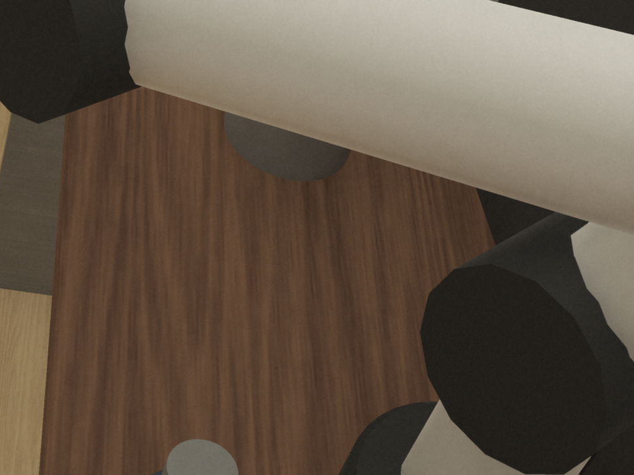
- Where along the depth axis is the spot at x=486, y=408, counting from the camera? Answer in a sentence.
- The spot at x=486, y=408 is at a depth of 62.1 centimetres.
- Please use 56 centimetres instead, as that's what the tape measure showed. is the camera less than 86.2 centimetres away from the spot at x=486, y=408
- Yes.
